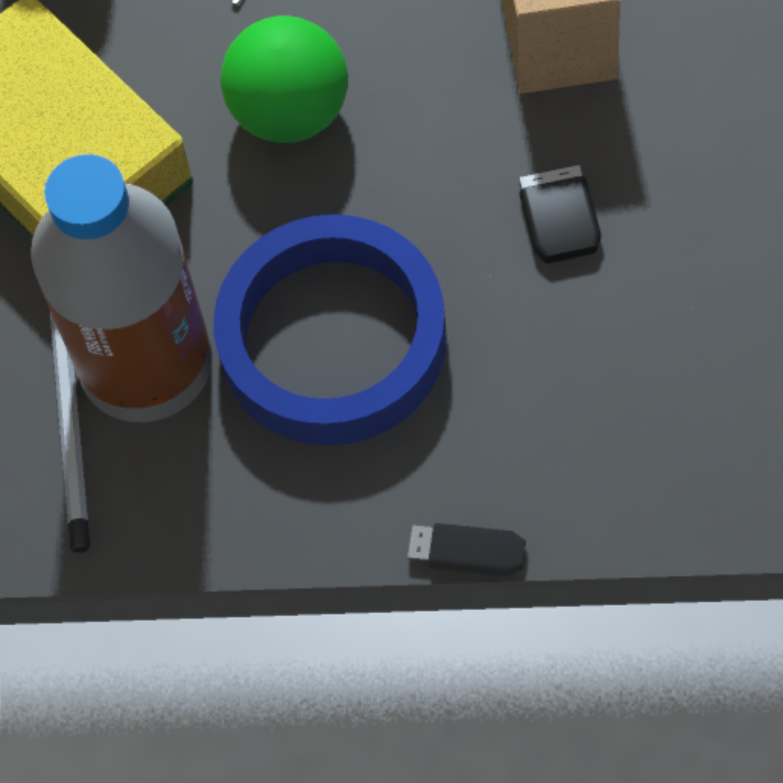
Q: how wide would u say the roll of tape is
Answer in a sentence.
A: I'd put it at 9.8 centimeters.
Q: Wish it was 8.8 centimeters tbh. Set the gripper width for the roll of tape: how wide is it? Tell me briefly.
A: About 9.8 centimeters.
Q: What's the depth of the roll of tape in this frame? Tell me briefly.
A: Close to 108.7 centimeters.
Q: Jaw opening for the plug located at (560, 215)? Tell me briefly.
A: Probably around 3 centimeters.
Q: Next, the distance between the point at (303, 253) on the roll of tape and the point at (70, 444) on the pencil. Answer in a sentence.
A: The distance is about 12.9 centimeters.
